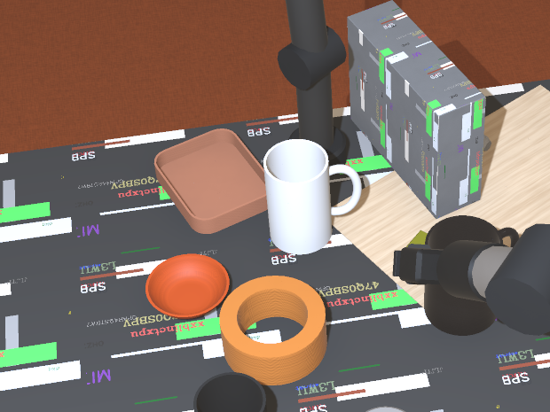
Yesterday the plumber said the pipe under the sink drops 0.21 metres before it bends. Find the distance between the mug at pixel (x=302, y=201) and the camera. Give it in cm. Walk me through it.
Actual size ≈ 11.0 cm
Opposite edges: (267, 199), (361, 190)
Size in pixels = sqrt((361 - 267)^2 + (199 - 190)^2) = 94 px
Focal length ≈ 1470 px
Depth = focal length * actual size / size in pixels = 1470 * 11.0 / 94 = 172.0 cm
